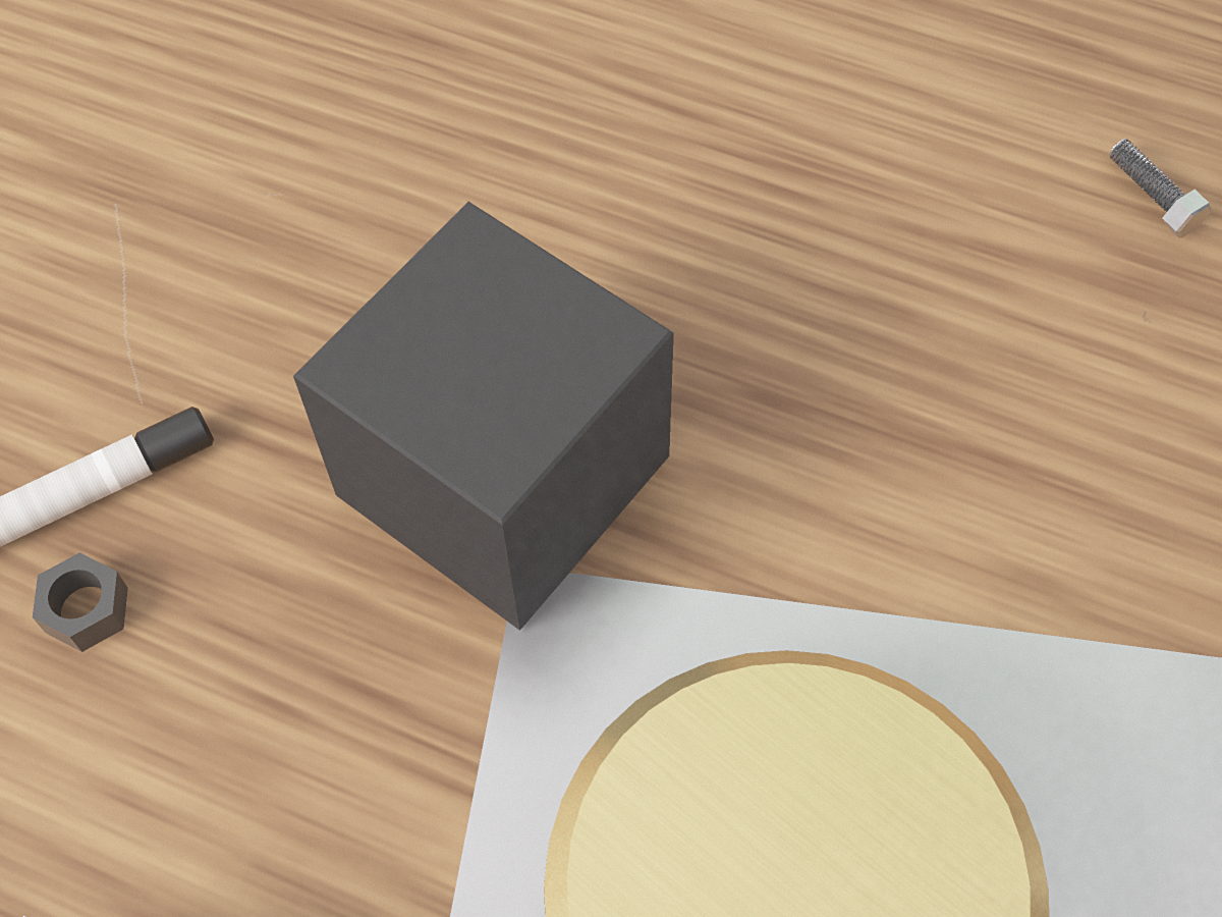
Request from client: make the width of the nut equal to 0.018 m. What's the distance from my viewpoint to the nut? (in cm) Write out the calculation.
Actual span ≈ 1.8 cm
Endpoints: (39, 625), (121, 579)
Apparent span = √((121 - 39)² + (625 - 579)²) = 94 px
Focal length ≈ 1650 px
Depth = focal length × actual span / apparent span = 1650 × 1.8 / 94 = 31.6 cm
